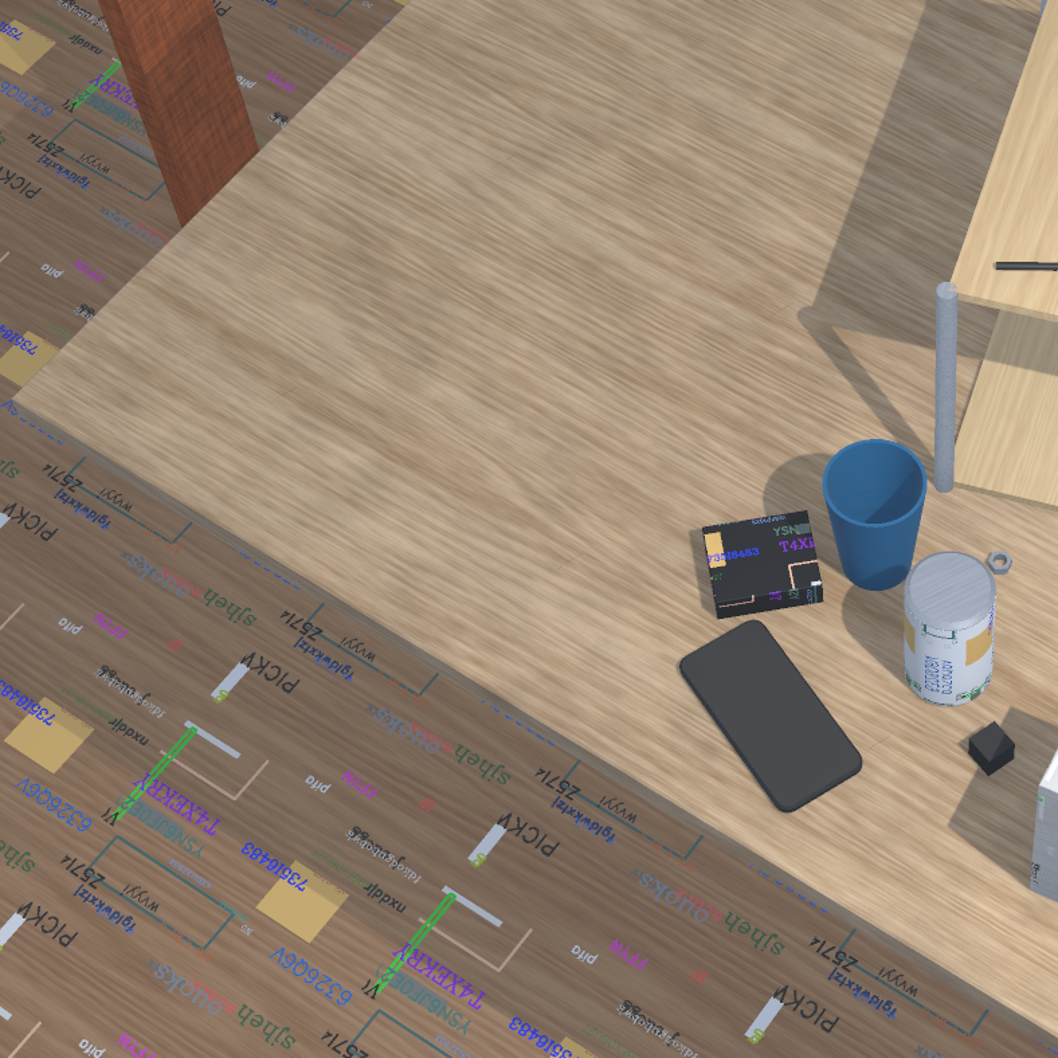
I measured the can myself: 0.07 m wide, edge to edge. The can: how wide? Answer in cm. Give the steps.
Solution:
Physical size = 7.0 cm (your figure)
There's nothing to calculate: the width is 7.0 cm.
